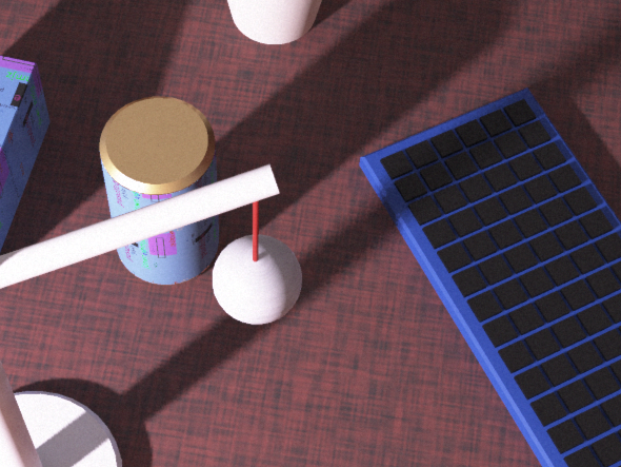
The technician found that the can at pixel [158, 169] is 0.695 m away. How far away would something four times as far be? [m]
2.78

